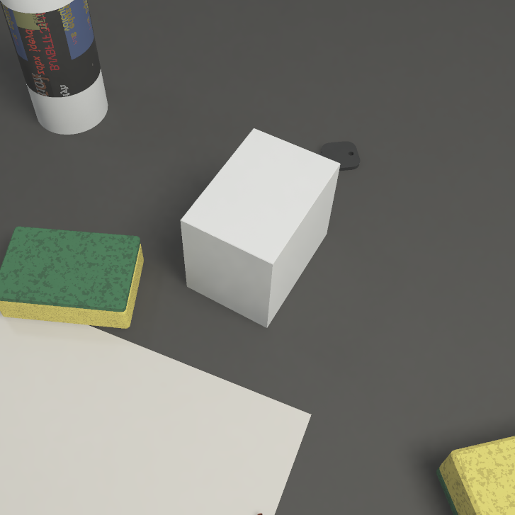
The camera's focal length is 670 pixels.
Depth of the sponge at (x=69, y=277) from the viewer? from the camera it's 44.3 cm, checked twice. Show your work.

Distance from the camera = 44.3 cm (given)
So the depth is 44.3 cm.
